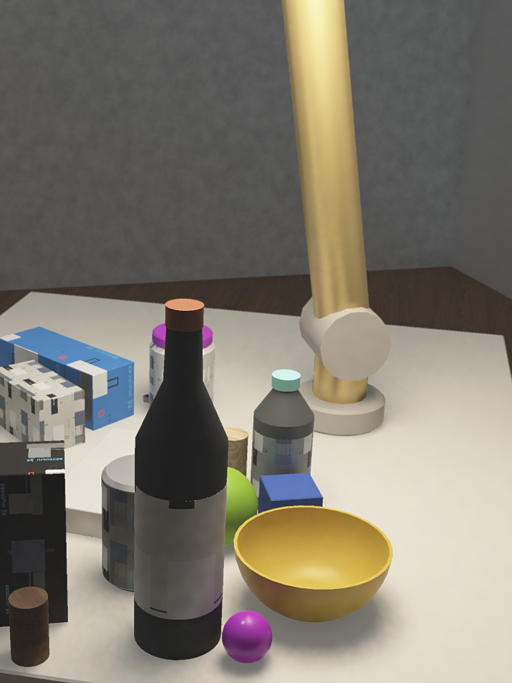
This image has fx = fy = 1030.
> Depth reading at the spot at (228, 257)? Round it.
478 cm
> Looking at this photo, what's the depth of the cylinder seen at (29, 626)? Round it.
84 cm
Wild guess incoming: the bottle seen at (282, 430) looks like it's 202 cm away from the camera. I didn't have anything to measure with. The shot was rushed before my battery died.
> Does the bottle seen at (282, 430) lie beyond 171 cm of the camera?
No
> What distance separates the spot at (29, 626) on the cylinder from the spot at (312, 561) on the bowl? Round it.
29 cm
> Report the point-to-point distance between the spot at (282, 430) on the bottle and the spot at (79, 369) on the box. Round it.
33 cm
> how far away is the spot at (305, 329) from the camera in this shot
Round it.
132 cm
